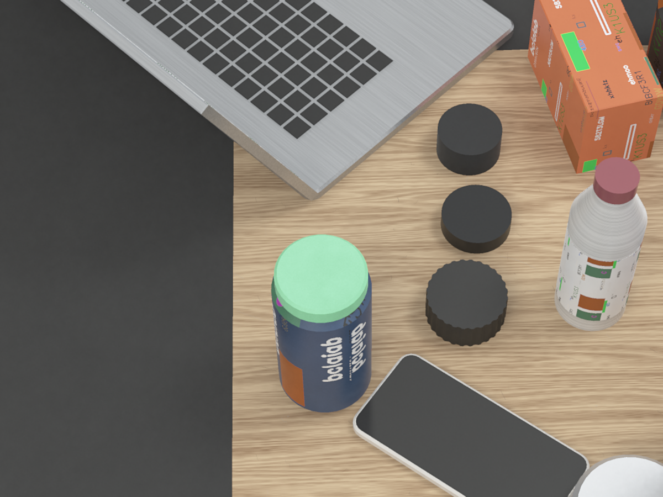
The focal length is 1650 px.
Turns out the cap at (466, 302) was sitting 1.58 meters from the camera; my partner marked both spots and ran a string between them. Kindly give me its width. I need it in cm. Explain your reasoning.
Distance from the camera = 158.0 cm, as given
Edge pixels: (425, 302), (506, 302)
Span in pixels = 506 − 425 = 81 px
Physical span = distance from the camera × span in pixels ÷ focal length = 158.0 × 81 ÷ 1650 = 7.8 cm
